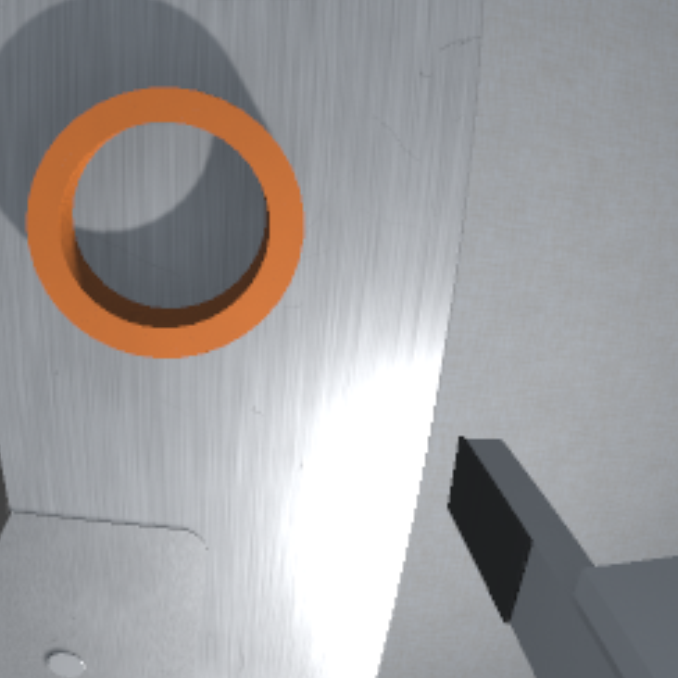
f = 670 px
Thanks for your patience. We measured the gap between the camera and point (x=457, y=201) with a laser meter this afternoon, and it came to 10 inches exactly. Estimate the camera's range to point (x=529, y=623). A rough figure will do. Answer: The camera is separated from point (x=529, y=623) by 3 inches.
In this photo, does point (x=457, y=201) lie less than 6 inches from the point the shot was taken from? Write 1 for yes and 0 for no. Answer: 0
